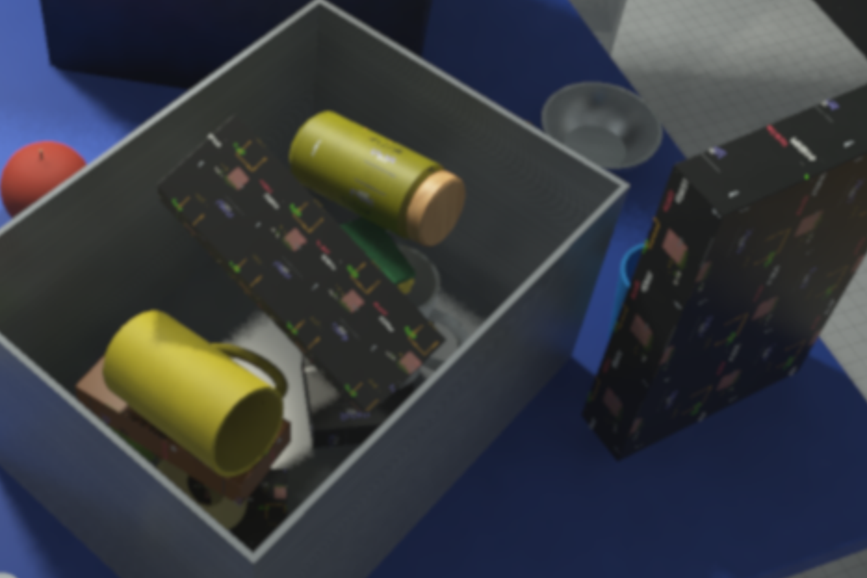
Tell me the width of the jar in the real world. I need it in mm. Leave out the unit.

58

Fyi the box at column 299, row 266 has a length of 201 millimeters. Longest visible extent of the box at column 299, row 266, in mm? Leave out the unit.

201

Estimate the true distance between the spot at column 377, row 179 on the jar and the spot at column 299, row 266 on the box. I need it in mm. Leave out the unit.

109

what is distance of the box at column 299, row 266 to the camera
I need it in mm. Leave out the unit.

847

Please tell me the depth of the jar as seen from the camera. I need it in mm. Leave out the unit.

920

